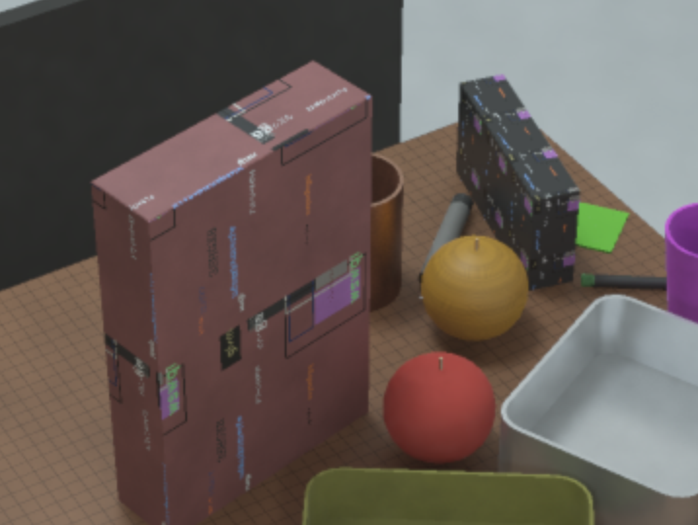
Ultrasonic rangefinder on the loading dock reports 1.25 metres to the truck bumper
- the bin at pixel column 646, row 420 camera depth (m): 1.79
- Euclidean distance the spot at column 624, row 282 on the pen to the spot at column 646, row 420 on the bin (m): 0.15
